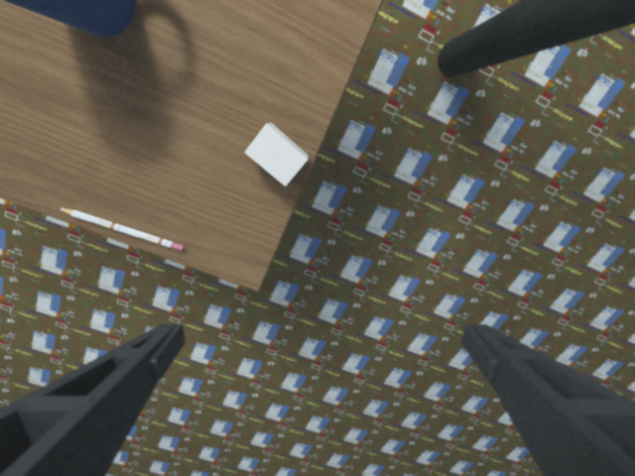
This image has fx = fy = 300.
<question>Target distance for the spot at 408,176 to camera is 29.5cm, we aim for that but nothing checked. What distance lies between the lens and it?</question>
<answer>93.5cm</answer>
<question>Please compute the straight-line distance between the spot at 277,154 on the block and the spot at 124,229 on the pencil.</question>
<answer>20.5cm</answer>
